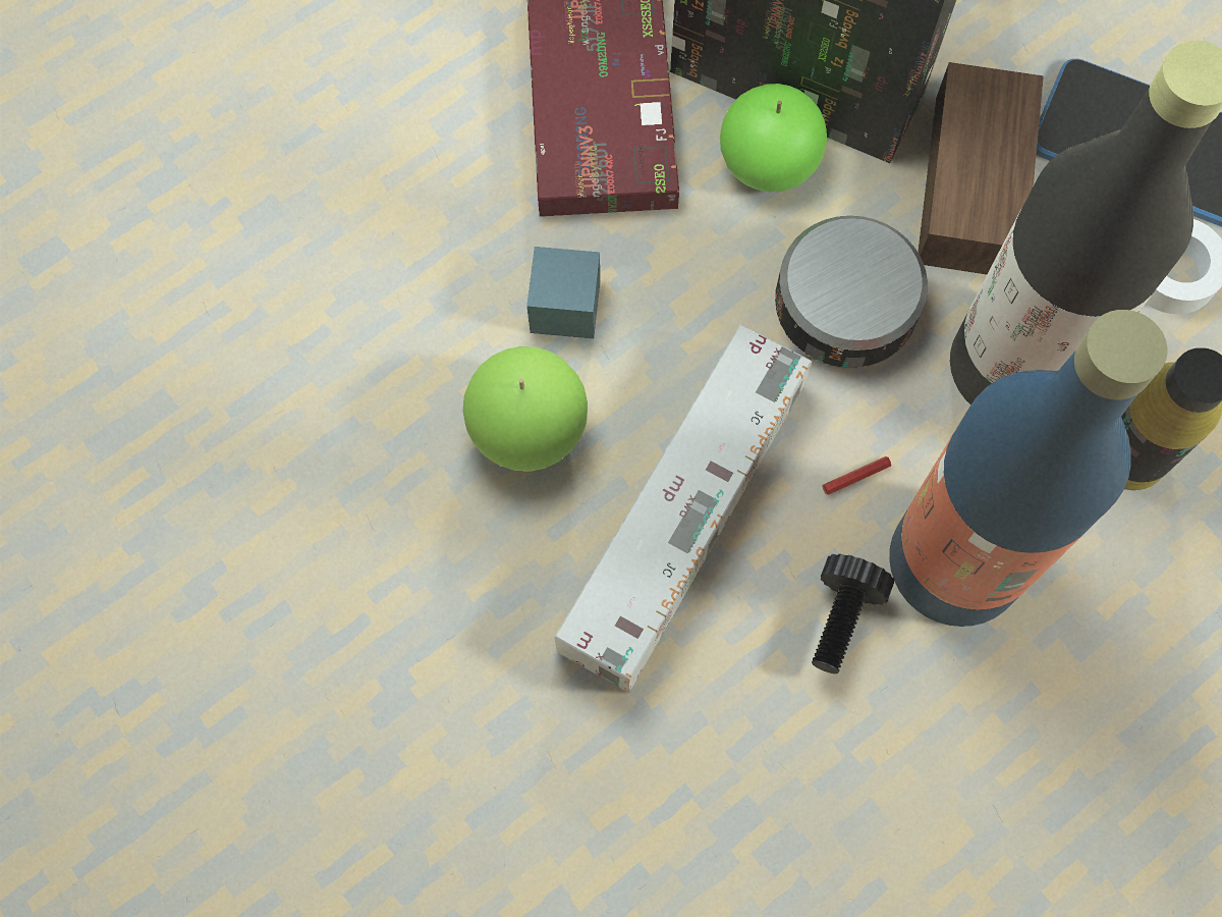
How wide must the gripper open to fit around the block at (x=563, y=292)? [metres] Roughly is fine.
0.04 meters.
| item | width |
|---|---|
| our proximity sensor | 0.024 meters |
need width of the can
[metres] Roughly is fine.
0.08 meters.
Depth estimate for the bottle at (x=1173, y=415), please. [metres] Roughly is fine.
0.78 meters.
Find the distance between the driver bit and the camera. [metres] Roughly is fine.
0.87 meters.
